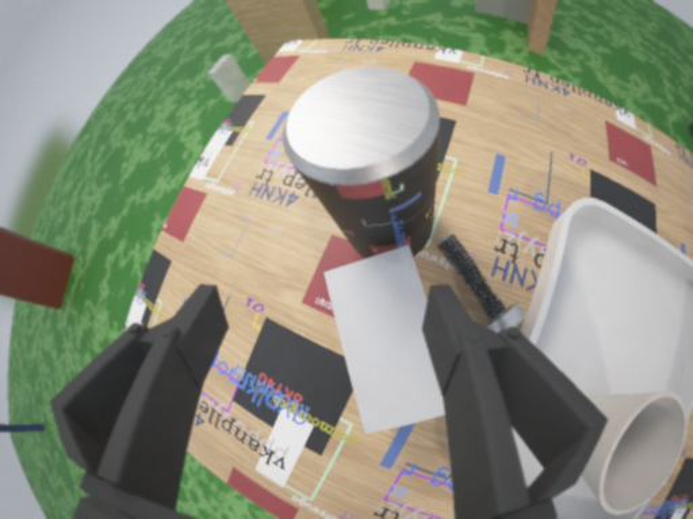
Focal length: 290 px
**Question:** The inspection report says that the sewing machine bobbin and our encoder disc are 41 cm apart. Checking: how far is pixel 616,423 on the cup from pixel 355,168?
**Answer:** I get 17.9 cm.

